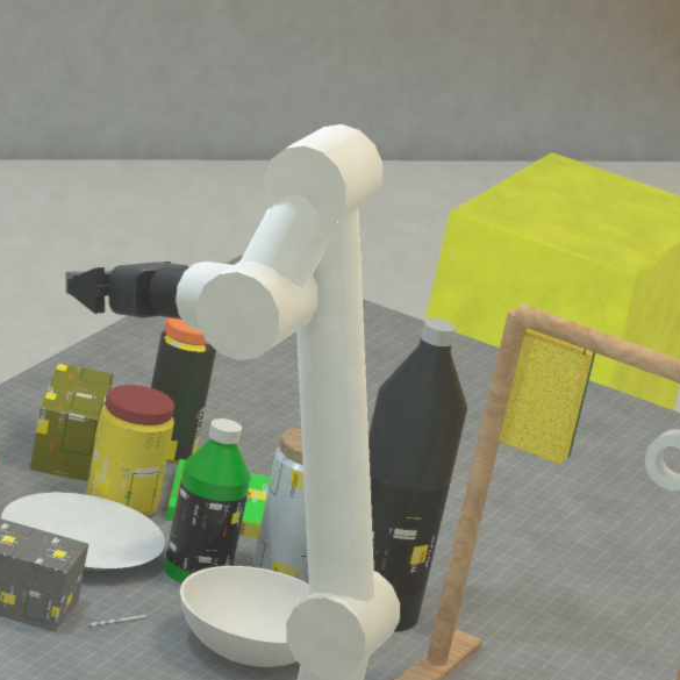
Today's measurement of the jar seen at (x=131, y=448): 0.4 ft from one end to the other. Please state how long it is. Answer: 0.4 ft.
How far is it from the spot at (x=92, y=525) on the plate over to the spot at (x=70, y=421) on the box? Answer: 0.4 ft.
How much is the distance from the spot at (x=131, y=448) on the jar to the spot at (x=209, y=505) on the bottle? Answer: 0.5 ft.
